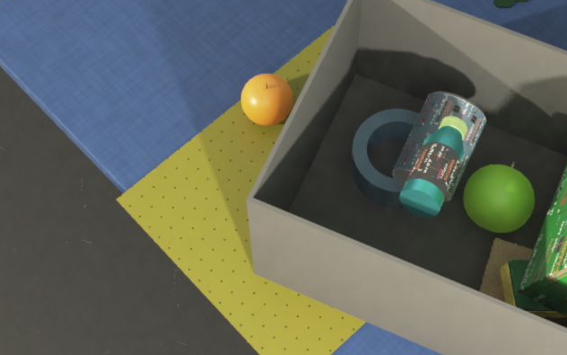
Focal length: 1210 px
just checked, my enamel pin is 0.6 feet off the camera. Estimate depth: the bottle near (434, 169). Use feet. Approximately 4.2 feet.
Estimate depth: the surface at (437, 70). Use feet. Roughly 4.7 feet.
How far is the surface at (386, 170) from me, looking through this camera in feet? It's about 4.9 feet away.
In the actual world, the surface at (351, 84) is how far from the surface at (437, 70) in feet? Around 0.4 feet, point to point.
